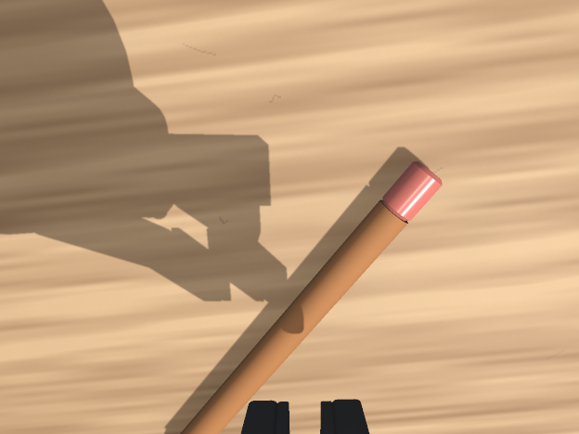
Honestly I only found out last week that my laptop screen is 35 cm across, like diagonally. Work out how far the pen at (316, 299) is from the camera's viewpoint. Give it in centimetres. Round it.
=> 11 cm
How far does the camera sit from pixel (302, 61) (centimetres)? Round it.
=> 10 cm
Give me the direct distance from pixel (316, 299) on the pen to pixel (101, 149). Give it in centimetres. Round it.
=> 7 cm
